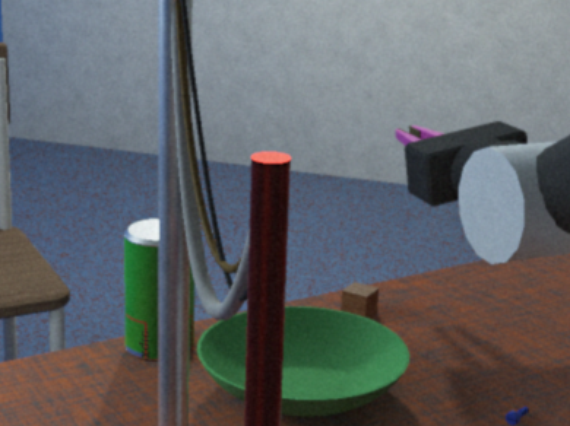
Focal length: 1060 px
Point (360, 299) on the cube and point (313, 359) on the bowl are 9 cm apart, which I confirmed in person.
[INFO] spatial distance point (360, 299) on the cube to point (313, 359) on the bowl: 9 cm
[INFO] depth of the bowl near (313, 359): 77 cm
